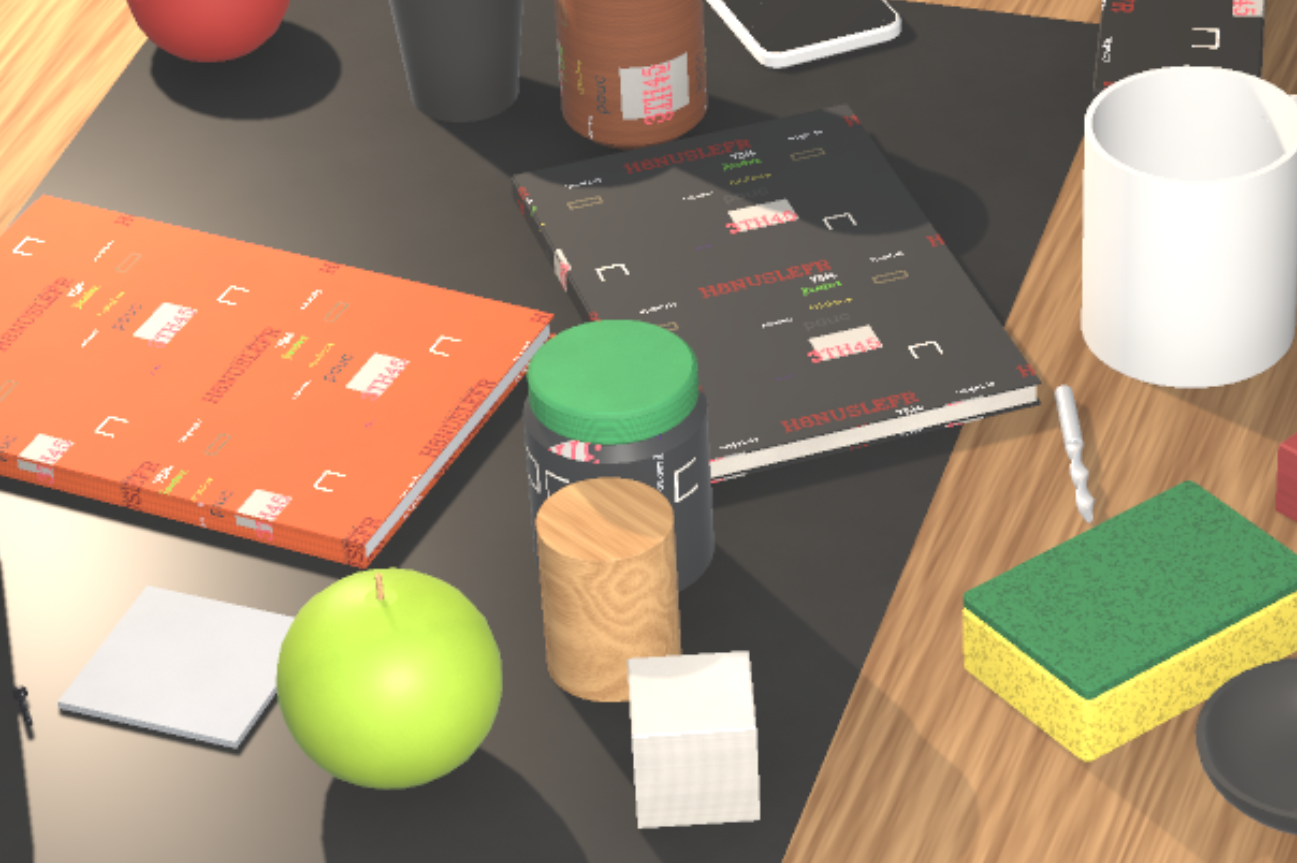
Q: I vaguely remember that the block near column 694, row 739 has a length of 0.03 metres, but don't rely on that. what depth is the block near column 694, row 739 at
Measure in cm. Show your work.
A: Real span ≈ 6.1 cm
Endpoints: (689, 654), (700, 824)
Apparent span = √((700 - 689)² + (824 - 654)²) = 170 px
Focal length ≈ 4420 px
Depth = focal length · real span / apparent span = 4420 · 6.1 / 170 = 158.6 cm
